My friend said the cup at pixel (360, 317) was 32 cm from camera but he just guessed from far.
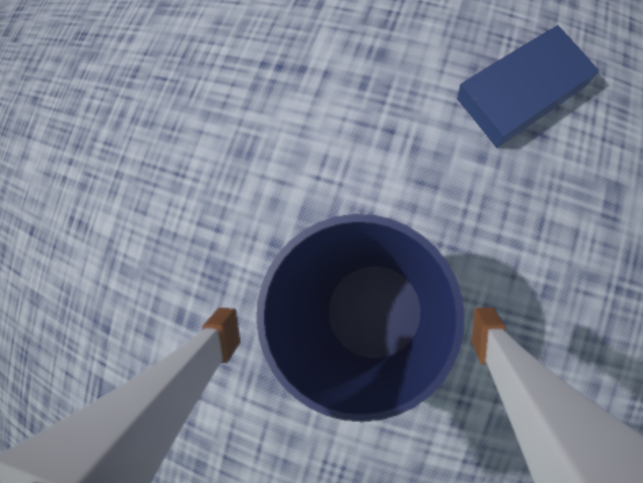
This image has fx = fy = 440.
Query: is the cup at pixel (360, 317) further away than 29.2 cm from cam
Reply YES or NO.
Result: NO.
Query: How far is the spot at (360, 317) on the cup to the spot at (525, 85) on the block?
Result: Measured point to point, the spot at (360, 317) on the cup and the spot at (525, 85) on the block are 15.6 cm apart.
